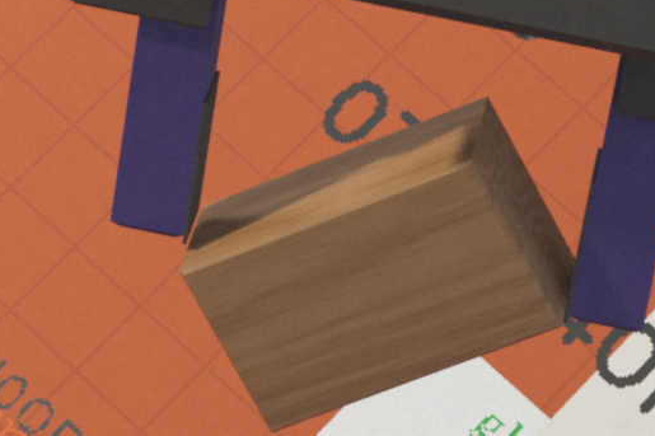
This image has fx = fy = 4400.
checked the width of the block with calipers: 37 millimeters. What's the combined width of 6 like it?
That would be 222 millimeters.

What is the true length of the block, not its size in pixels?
It's 55 millimeters long.

